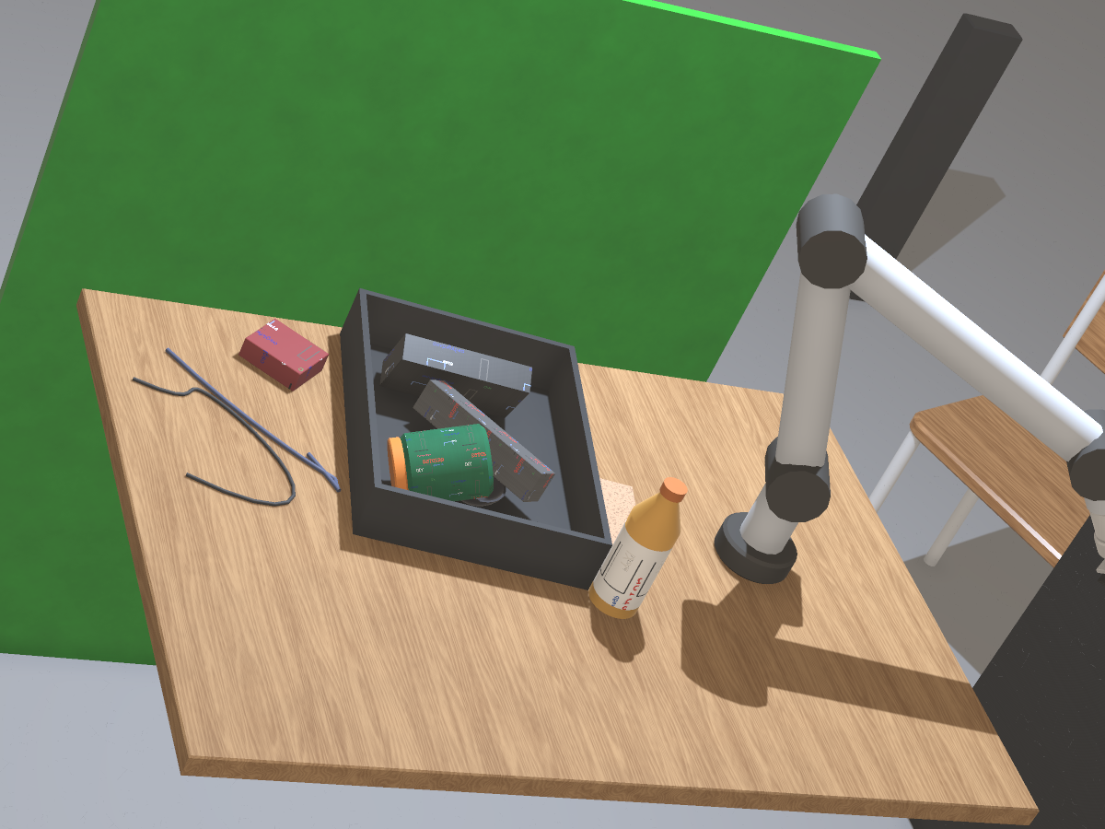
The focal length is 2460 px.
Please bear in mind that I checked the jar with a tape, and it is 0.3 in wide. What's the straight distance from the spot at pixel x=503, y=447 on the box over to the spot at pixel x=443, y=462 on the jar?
about 0.4 ft

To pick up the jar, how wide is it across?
That 0.3 in doesn't fit this picture. I'd estimate 0.3 ft.

